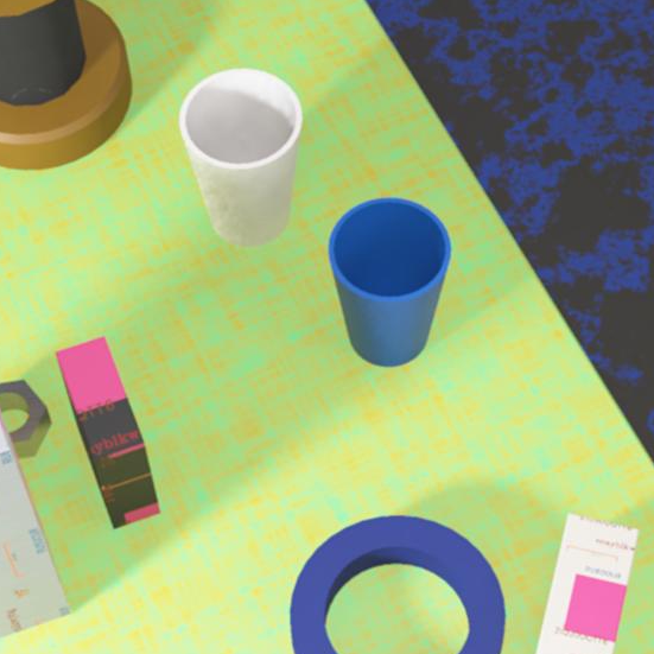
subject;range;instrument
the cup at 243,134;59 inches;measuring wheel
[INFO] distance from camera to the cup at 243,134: 59 inches
